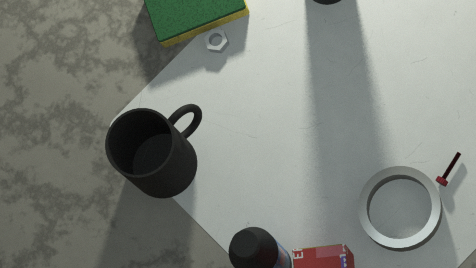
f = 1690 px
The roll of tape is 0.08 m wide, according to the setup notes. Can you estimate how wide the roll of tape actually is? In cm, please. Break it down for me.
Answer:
True span: about 8.0 cm (given)
Answer: 8.0 cm
